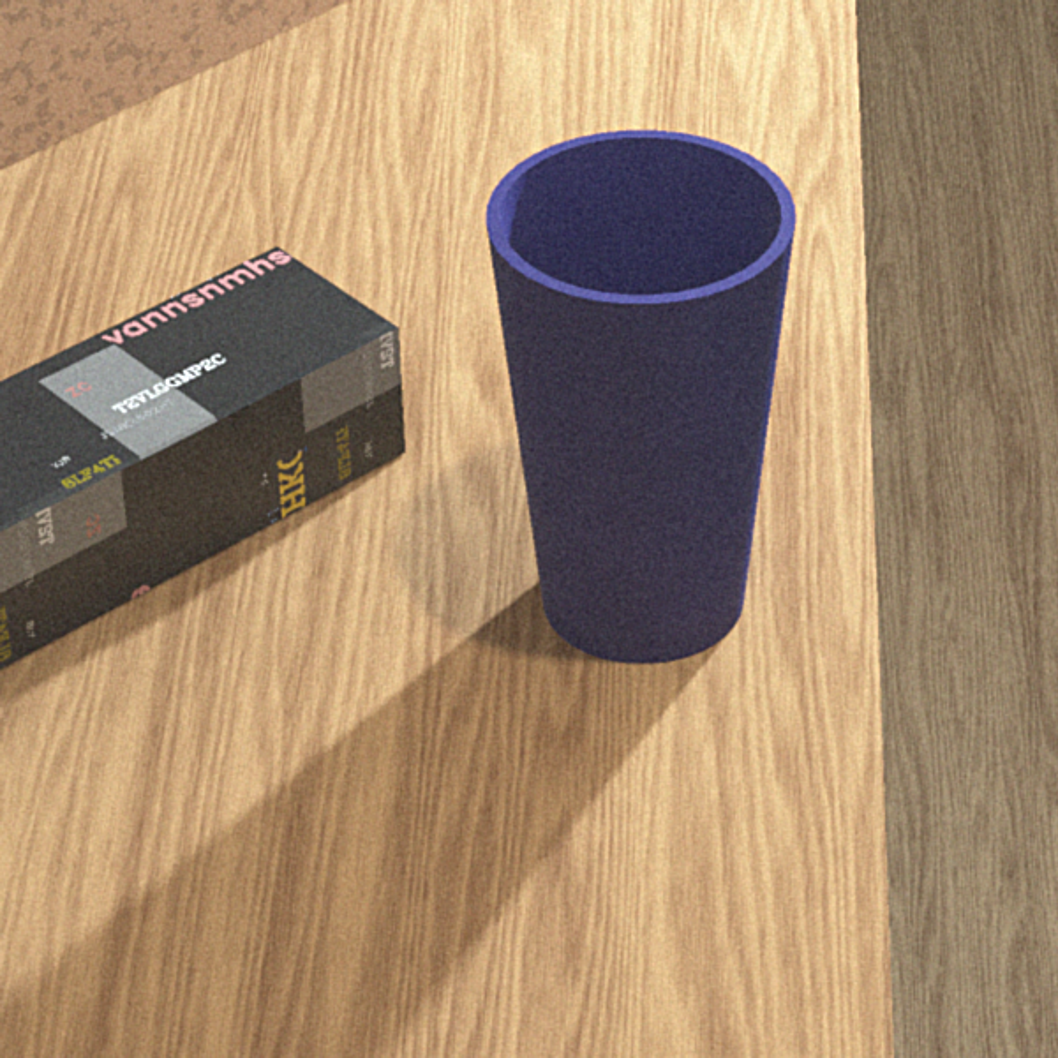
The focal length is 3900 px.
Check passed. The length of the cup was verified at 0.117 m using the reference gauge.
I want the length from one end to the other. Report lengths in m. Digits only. 0.117
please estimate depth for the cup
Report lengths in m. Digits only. 0.802
